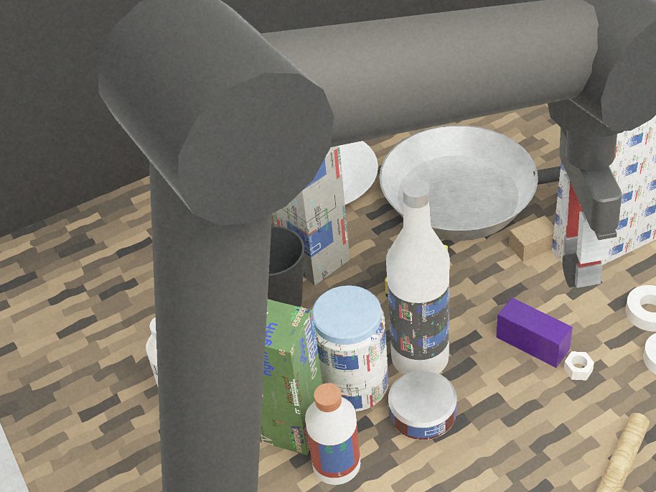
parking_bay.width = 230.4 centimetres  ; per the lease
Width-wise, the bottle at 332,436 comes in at 5.6 centimetres.
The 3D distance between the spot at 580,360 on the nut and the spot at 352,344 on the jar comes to 31.9 centimetres.
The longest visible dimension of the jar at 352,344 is 16.3 centimetres.
